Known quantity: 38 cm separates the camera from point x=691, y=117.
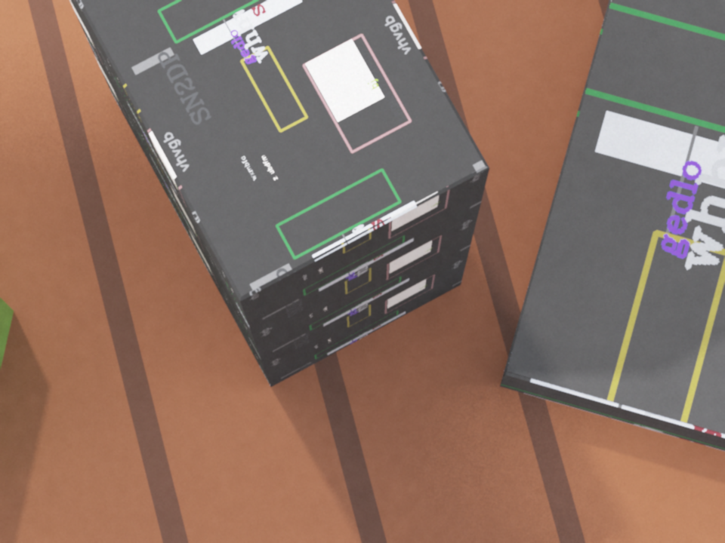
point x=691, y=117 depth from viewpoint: 38 cm
